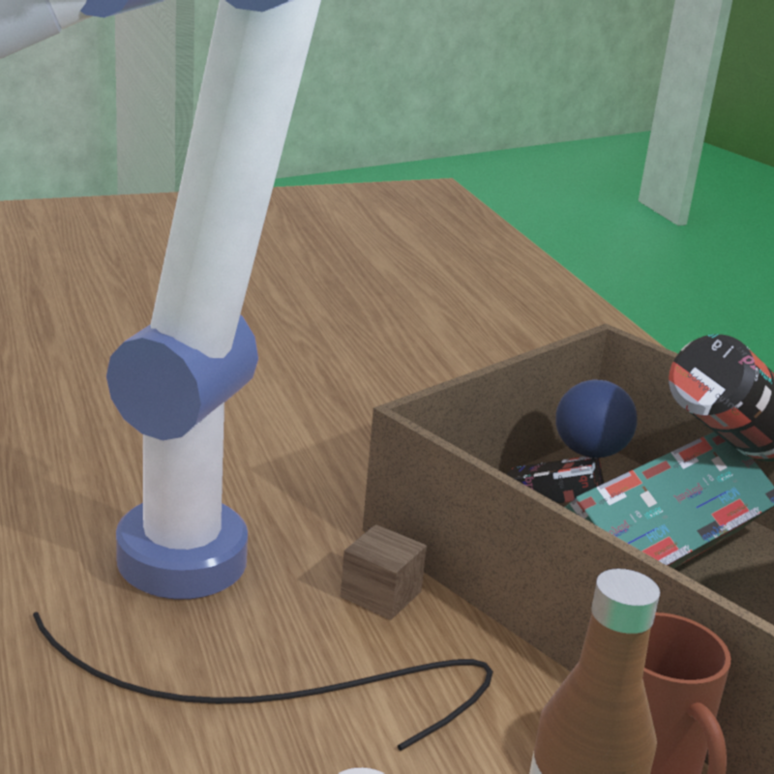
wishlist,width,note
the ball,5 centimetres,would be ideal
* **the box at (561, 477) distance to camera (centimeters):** 100
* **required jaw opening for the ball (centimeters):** 7
